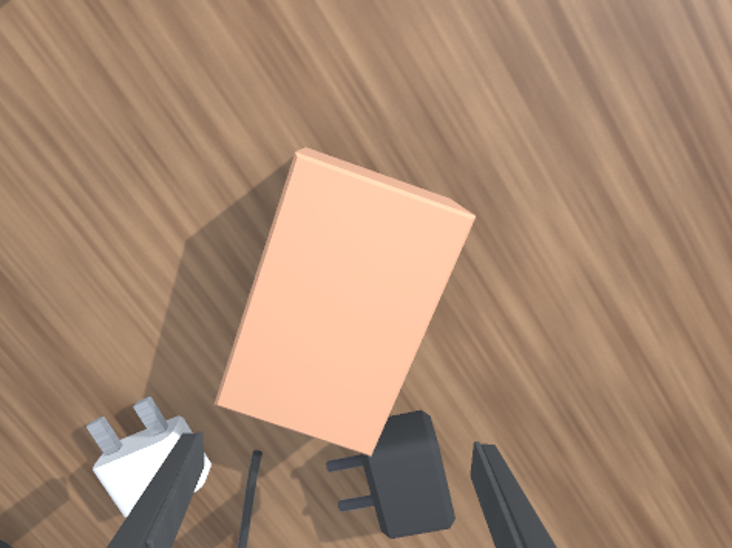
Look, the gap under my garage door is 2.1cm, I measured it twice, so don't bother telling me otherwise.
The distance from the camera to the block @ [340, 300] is 15.4cm.
